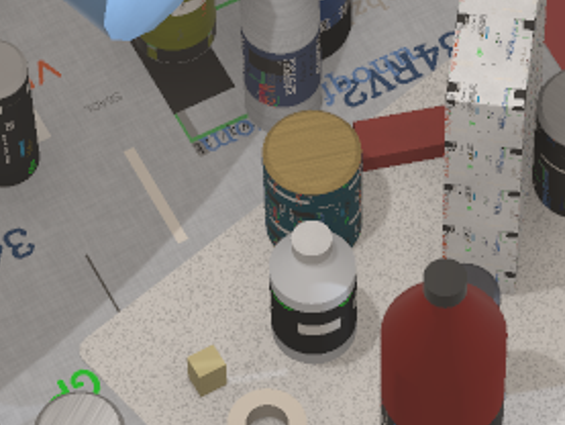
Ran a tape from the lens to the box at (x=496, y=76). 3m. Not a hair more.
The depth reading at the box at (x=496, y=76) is 3m.
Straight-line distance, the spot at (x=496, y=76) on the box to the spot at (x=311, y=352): 0.29m.
